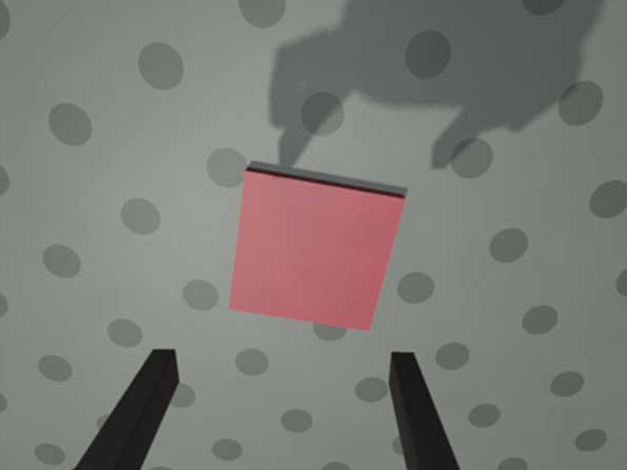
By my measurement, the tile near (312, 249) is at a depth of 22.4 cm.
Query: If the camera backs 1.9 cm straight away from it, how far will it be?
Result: 24.3 cm
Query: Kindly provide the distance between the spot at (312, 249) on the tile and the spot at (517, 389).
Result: Roughly 16.2 cm
